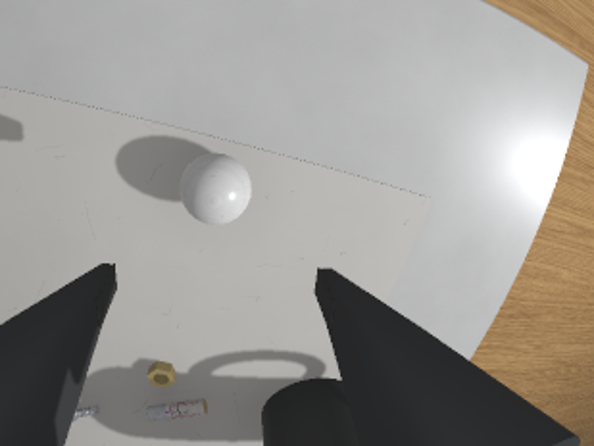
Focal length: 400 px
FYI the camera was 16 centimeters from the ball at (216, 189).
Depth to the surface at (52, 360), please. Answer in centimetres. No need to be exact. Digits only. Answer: 6
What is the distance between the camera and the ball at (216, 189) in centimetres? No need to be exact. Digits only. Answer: 16
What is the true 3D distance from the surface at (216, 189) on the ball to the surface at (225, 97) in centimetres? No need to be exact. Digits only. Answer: 5
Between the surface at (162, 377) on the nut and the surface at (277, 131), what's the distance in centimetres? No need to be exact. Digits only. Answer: 17
